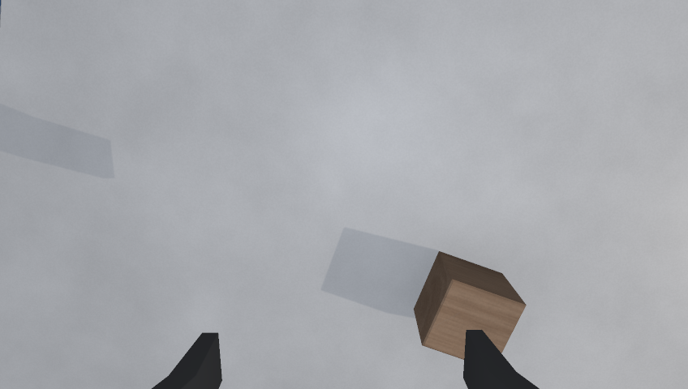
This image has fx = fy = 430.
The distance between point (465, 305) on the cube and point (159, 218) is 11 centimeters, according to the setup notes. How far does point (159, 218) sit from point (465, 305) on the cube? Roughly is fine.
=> 11 centimeters.
